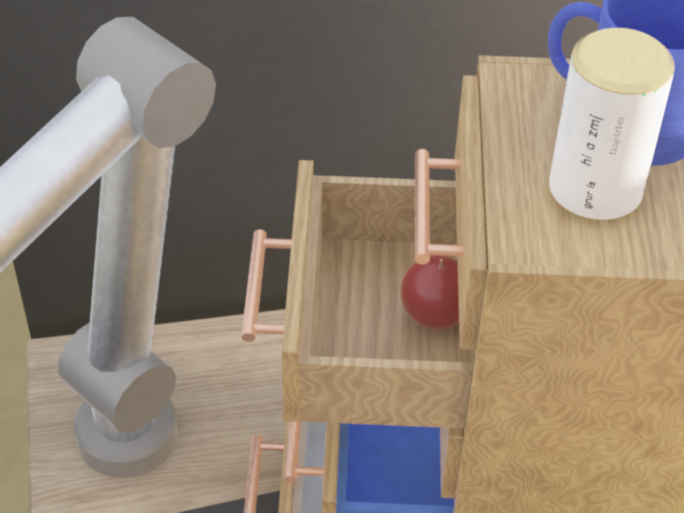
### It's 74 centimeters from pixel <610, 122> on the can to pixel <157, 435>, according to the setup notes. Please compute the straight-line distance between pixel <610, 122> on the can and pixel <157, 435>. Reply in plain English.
Taking depth into account, pixel <610, 122> on the can and pixel <157, 435> are 74 centimeters apart.

